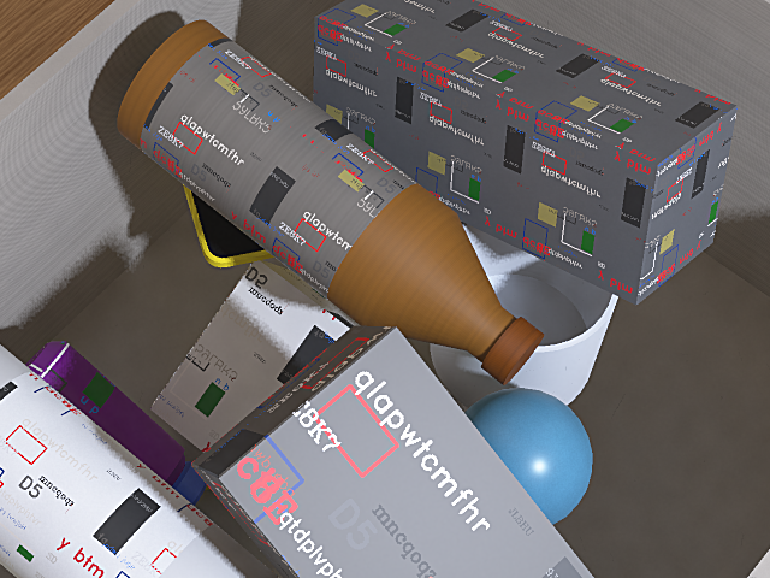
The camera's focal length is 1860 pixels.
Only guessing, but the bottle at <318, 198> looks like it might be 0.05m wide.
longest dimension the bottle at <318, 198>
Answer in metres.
0.22
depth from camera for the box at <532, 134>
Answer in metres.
0.84
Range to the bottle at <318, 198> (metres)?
0.84
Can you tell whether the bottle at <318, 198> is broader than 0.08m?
no
